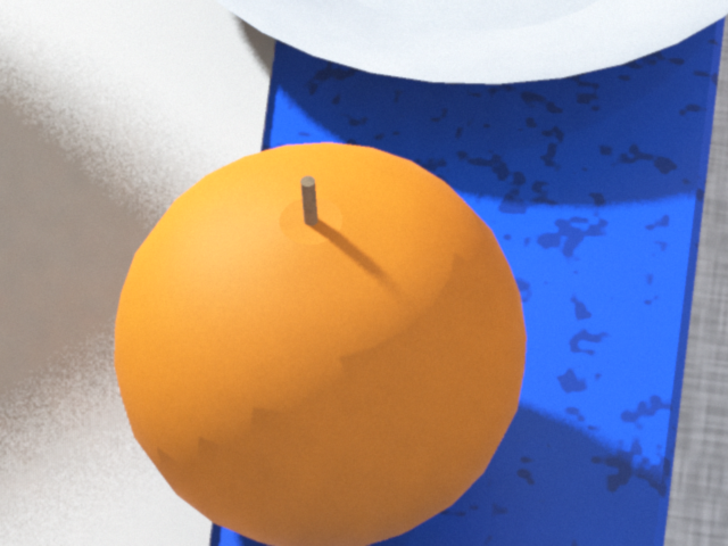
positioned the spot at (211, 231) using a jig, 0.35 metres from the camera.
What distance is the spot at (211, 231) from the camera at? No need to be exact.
0.35 metres
